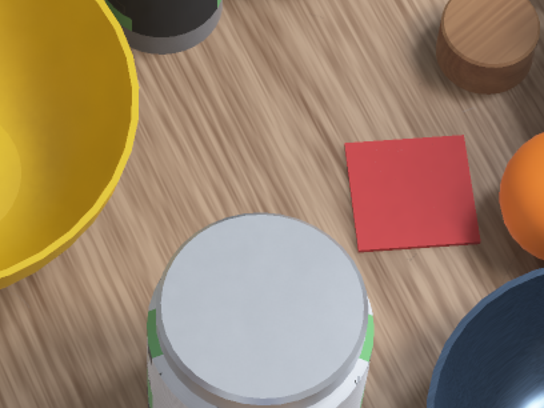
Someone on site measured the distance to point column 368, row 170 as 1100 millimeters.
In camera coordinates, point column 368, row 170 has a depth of 1100 millimeters.
